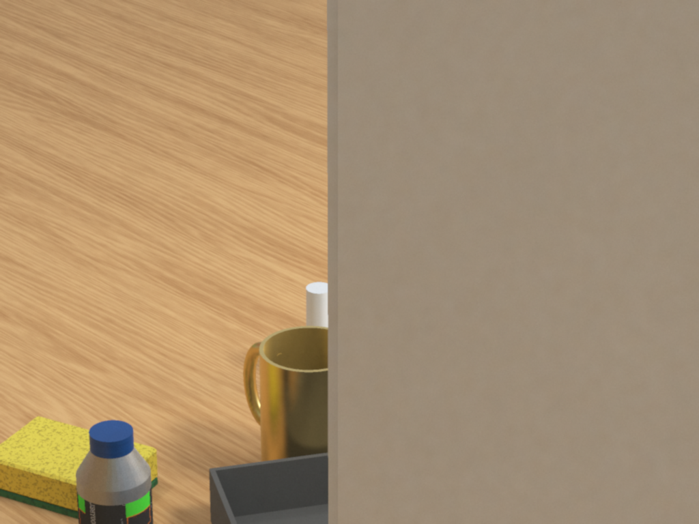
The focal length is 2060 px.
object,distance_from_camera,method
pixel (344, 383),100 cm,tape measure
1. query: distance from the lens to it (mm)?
1000 millimeters.
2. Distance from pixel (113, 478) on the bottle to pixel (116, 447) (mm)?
21 millimeters.
